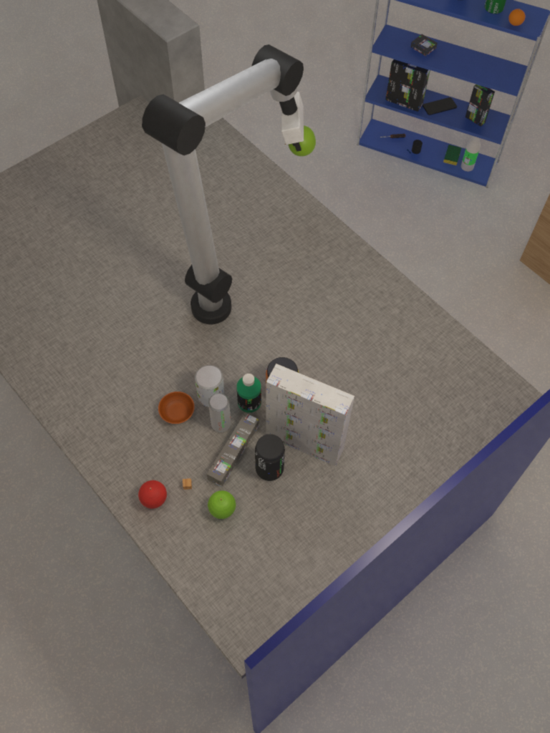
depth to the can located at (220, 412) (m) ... 2
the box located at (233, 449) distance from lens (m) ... 2.1
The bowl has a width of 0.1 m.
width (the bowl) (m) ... 0.1
